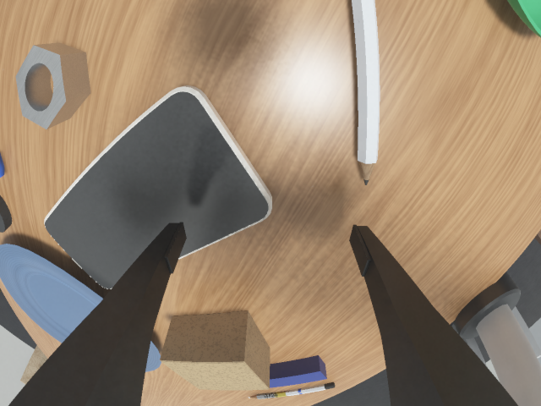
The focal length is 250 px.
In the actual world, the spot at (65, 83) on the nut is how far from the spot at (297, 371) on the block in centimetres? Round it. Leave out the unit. 30
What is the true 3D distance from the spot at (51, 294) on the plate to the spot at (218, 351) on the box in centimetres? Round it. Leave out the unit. 21
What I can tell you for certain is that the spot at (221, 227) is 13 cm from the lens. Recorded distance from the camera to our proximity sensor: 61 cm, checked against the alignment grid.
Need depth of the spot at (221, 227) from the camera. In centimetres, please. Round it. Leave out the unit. 13
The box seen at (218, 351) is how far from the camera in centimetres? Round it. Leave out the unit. 15
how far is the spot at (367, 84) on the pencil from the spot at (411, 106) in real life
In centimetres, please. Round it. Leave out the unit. 3
